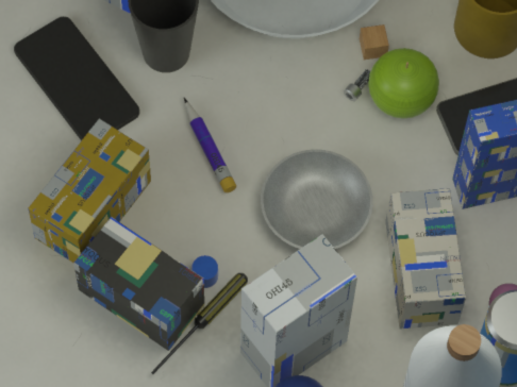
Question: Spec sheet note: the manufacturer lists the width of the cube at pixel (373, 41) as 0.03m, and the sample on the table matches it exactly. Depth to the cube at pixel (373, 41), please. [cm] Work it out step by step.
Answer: True span = 3.0 cm (from the question)
Edges: (361, 44), (387, 40)
Apparent span = sqrt((387 - 361)^2 + (44 - 40)^2) = 26 px
Focal length: about 1930 px
Distance = focal length * true span / apparent span = 1930 * 3.0 / 26 = 222.7 cm
